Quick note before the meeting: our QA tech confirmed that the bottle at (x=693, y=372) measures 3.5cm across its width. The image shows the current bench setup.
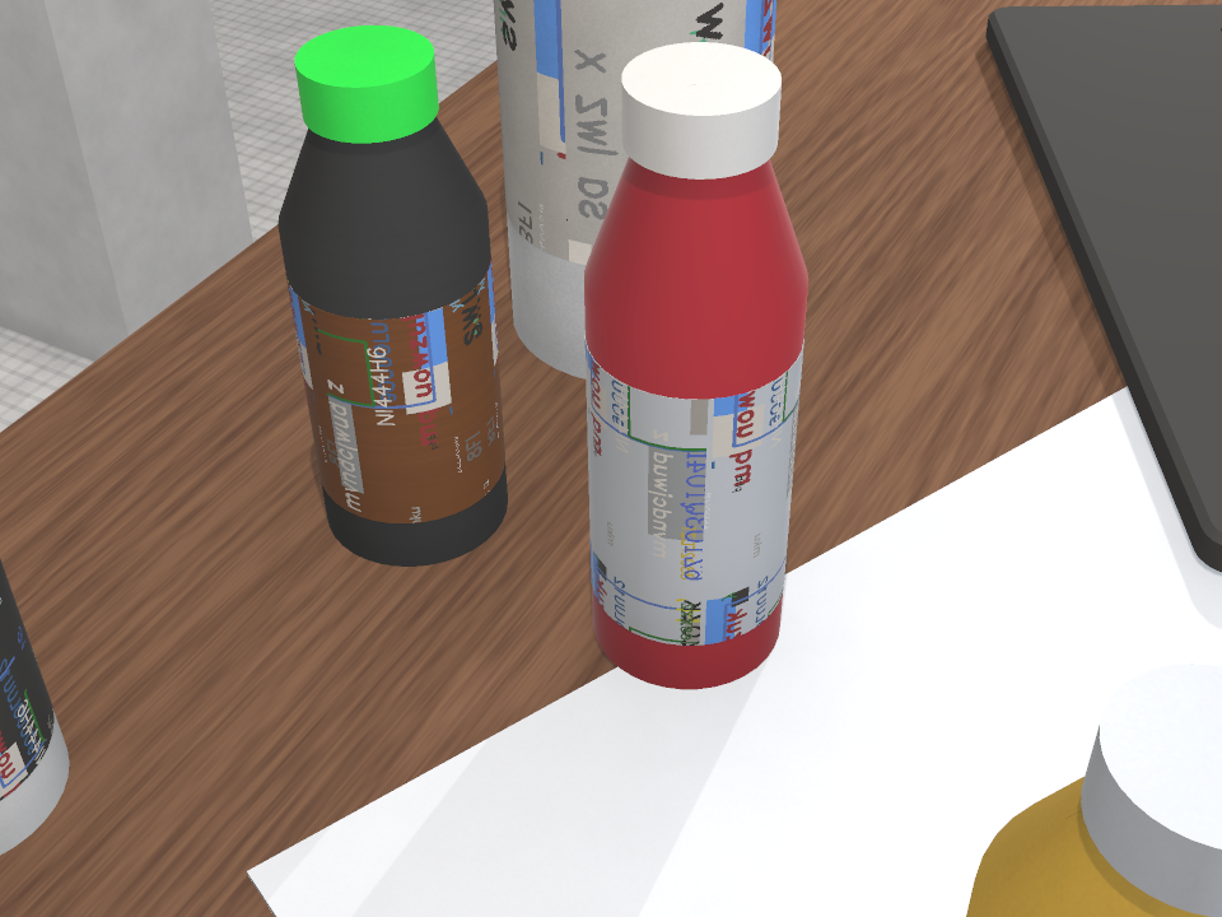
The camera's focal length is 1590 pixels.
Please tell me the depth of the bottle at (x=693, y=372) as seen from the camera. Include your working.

Physical size = 3.5 cm (as stated)
Opposite edges: (586, 365), (801, 365)
Size in pixels = 801 − 586 = 215 px
Depth = focal length × physical size ÷ size in pixels = 1590 × 3.5 ÷ 215 = 25.9 cm
